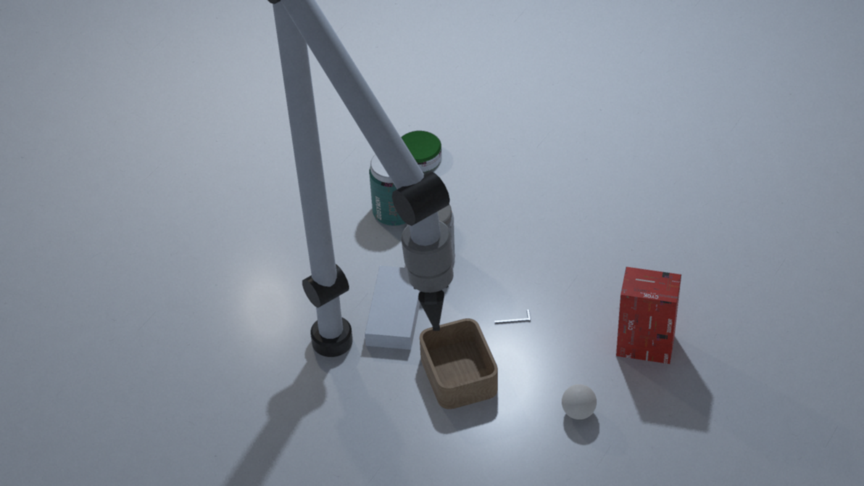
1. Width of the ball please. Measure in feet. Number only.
0.2
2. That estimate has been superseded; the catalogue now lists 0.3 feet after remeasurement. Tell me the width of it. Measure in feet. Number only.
0.3
